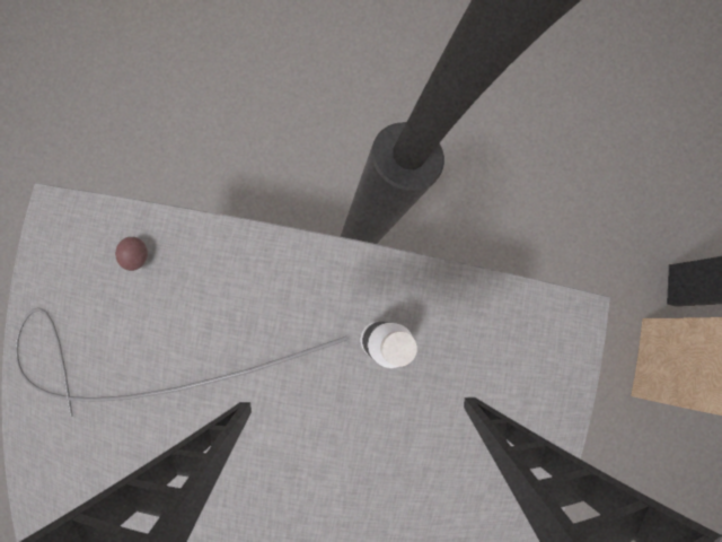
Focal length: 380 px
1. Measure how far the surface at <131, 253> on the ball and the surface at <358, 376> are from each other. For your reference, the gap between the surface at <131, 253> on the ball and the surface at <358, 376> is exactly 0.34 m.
0.34 m
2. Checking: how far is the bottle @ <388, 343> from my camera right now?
0.37 m from the camera.
